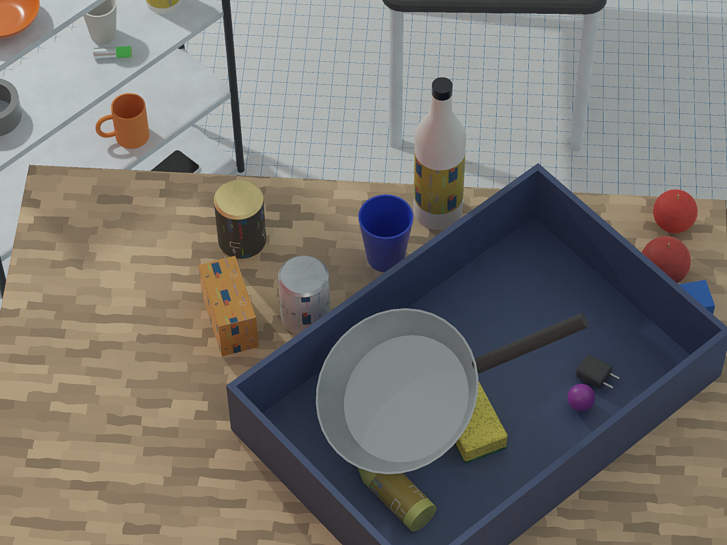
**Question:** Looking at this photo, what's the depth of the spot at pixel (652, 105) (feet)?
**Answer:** About 15.3 ft

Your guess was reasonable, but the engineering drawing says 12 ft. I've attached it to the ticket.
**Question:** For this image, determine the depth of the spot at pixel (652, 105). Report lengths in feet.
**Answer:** 12 ft

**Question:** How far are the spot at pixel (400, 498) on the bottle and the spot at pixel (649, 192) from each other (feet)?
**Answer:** About 4.3 ft

